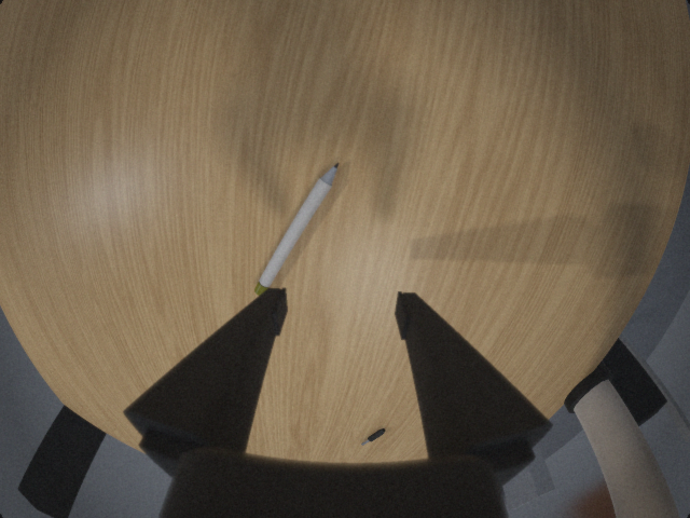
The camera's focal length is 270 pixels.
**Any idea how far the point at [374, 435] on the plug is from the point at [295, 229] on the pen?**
25.1cm.

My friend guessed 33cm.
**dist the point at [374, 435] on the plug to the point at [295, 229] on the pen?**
25.1cm.

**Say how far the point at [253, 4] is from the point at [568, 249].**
26.7cm.

